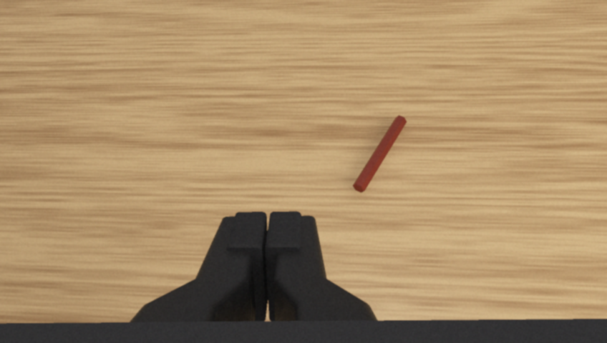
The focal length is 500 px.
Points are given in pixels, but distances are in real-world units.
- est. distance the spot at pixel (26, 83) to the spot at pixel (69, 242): 4.1 inches.
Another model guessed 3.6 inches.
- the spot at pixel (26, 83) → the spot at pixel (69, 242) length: 4.1 inches.
